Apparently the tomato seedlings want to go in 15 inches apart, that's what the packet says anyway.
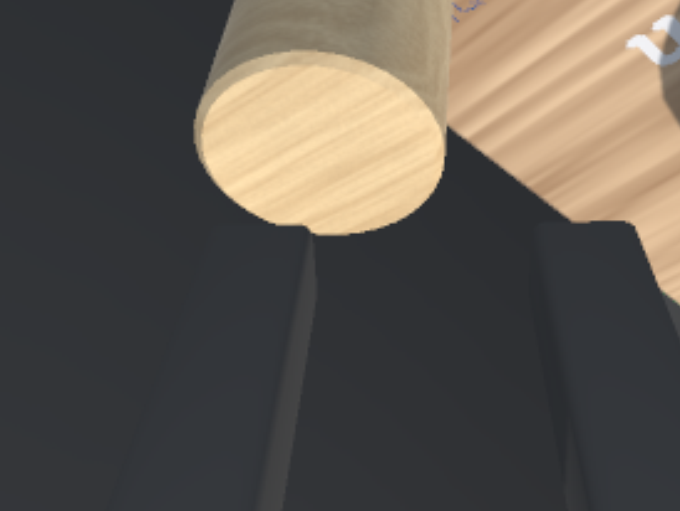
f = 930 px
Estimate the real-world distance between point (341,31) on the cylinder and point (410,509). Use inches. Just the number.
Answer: 22.3
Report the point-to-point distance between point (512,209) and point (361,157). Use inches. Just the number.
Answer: 31.8
